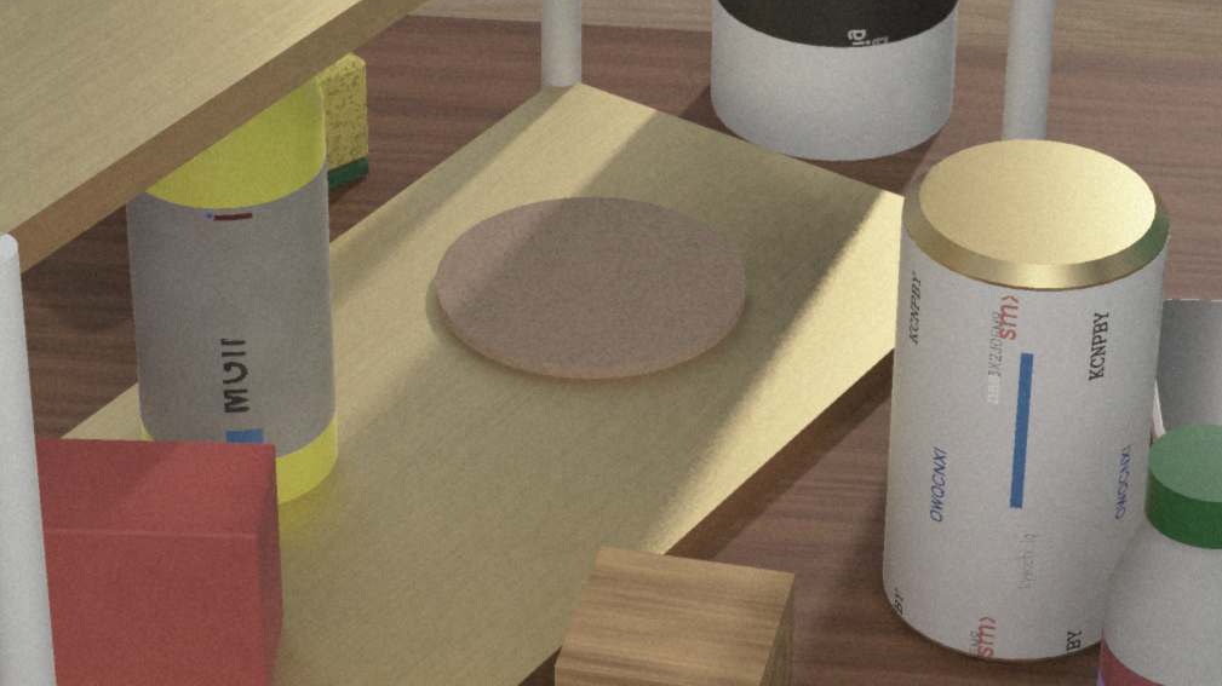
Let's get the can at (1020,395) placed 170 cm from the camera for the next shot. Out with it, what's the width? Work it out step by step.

Distance from the camera ≈ 101.5 cm
Opposite edges: (892, 394), (1152, 409)
Size in pixels = √((1152 − 892)² + (409 − 394)²) = 260 px
Focal length ≈ 4070 px
Real size = distance from the camera × size in pixels ÷ focal length = 101.5 × 260 ÷ 4070 = 6.5 cm
